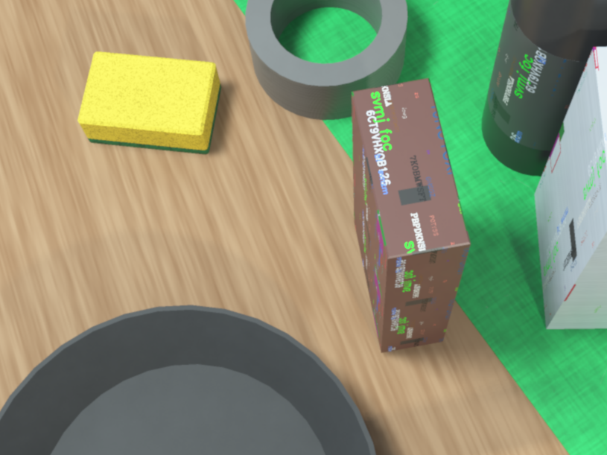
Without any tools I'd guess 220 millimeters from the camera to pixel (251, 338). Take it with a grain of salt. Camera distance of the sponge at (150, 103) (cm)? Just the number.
68.5
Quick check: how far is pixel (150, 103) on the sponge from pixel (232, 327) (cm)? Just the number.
17
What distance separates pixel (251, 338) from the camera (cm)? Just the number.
62.1
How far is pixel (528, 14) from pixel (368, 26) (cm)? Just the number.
21.4
